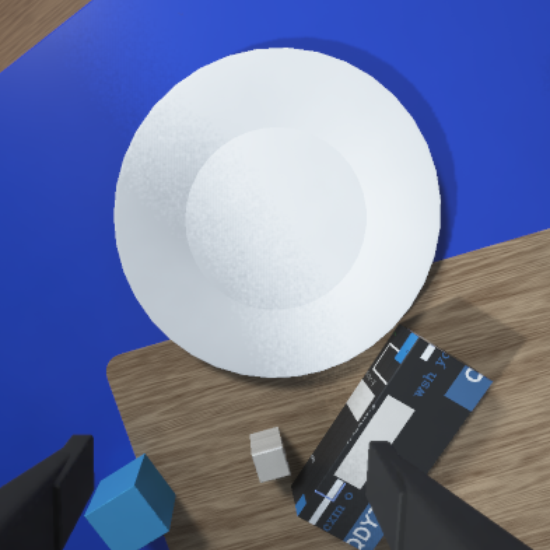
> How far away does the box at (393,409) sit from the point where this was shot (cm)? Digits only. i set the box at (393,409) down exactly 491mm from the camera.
49.1
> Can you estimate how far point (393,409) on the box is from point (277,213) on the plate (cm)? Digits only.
23.7
